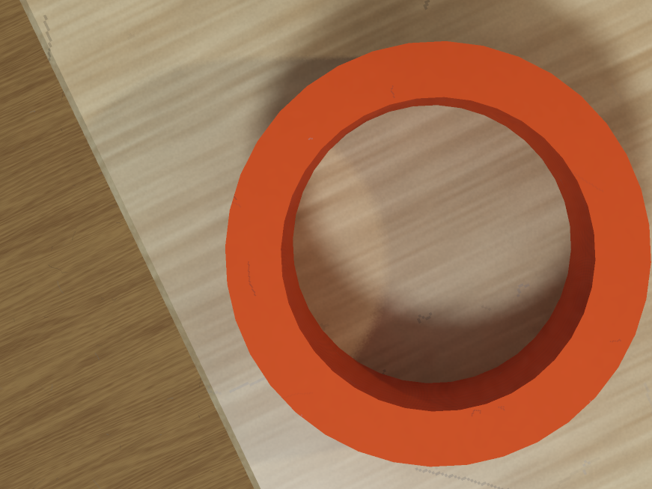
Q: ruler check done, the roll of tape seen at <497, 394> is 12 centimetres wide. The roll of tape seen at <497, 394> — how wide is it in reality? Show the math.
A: Actual size = 12.0 cm (as stated)
So the width is 12.0 cm.
